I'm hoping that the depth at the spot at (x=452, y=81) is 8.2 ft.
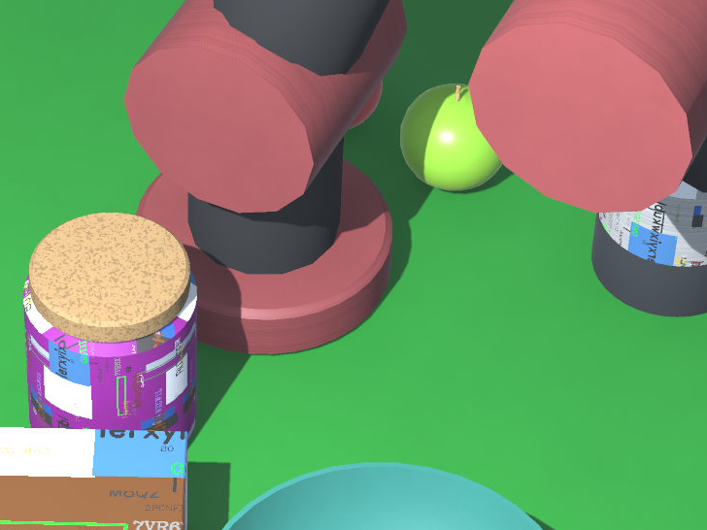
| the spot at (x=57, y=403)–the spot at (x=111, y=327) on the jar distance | 0.2 ft |
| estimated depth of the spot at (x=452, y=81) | 6.3 ft |
